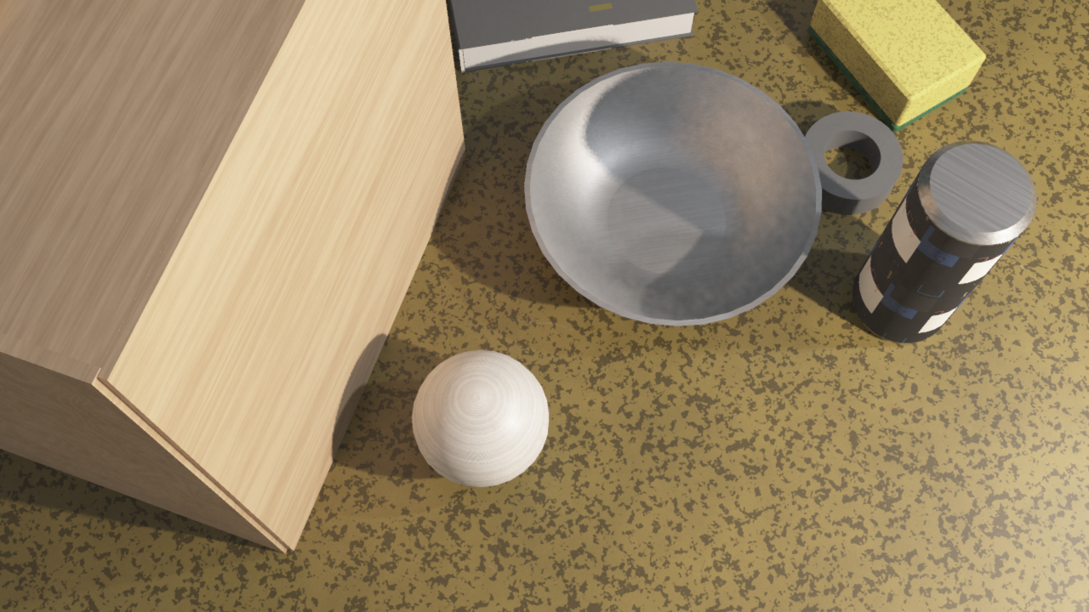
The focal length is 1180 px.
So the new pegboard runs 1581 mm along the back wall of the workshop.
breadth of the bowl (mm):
159
